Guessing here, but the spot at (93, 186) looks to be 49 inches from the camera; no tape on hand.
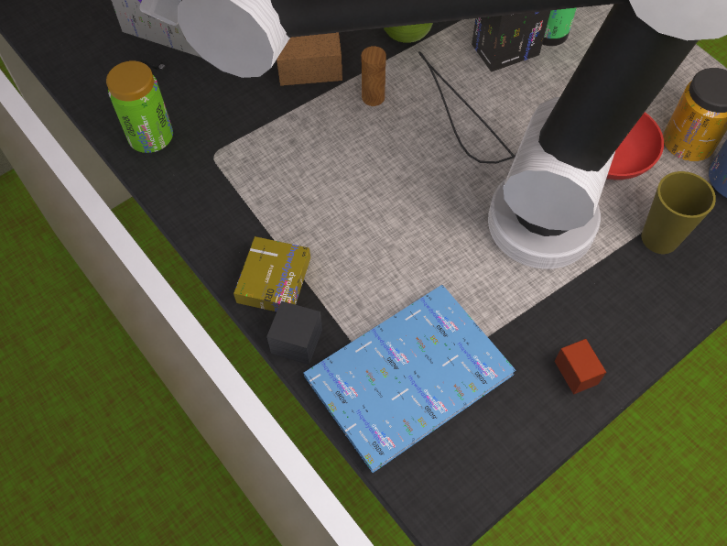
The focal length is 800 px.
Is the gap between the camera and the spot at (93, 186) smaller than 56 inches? no
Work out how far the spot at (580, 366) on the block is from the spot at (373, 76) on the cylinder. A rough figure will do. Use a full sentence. The 3D distance between the spot at (580, 366) on the block and the spot at (373, 76) on the cylinder comes to 19 inches.
